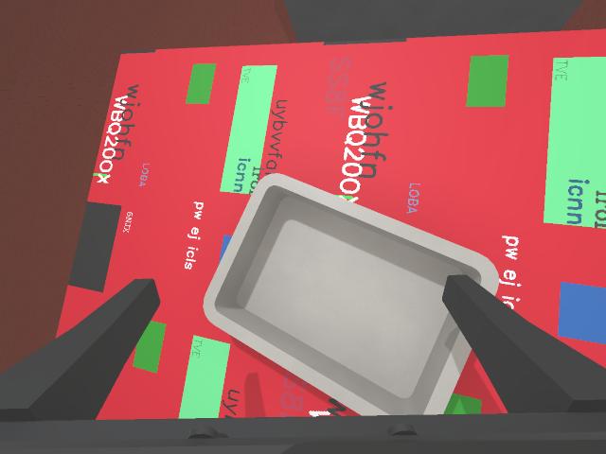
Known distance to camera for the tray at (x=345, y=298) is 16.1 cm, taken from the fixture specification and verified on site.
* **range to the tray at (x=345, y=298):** 16.1 cm
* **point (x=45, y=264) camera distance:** 105.3 cm
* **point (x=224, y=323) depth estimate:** 14.8 cm
